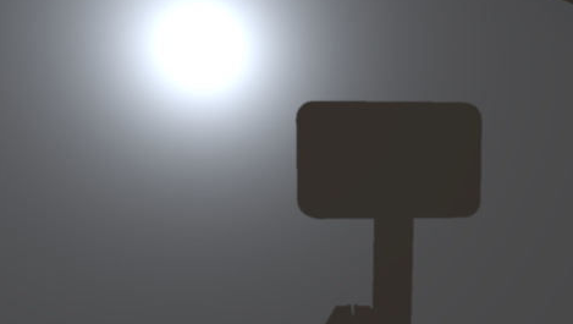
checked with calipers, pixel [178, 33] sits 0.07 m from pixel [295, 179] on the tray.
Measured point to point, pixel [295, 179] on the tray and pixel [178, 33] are 0.07 m apart.
